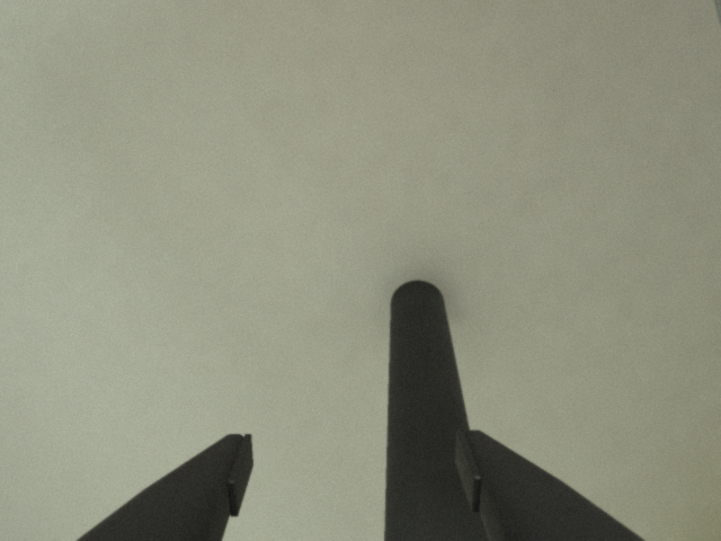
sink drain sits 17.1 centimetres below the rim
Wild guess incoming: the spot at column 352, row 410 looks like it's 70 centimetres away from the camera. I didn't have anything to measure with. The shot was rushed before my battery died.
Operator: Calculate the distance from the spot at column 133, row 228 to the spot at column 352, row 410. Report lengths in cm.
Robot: 50.1 centimetres
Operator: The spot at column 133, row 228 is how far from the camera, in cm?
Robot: 80.8 centimetres
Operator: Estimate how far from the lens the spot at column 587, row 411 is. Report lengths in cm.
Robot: 88.5 centimetres
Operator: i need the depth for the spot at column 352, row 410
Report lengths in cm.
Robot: 92 centimetres
